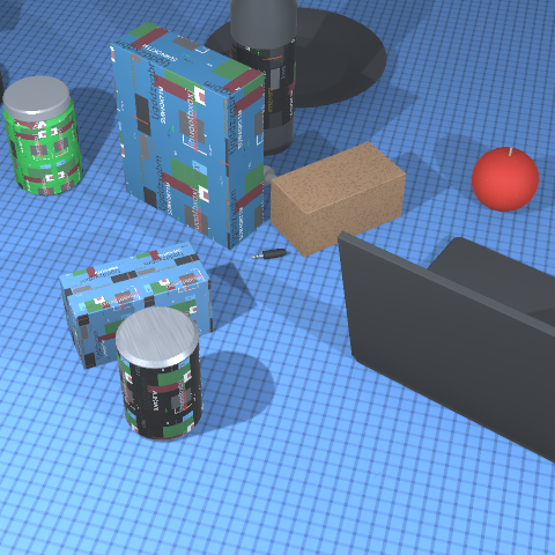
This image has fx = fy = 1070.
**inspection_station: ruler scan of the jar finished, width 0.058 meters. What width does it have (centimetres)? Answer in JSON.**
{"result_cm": 5.8}

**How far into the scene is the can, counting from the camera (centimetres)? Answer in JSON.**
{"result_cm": 68.6}

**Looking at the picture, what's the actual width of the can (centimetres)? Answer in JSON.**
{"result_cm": 5.3}

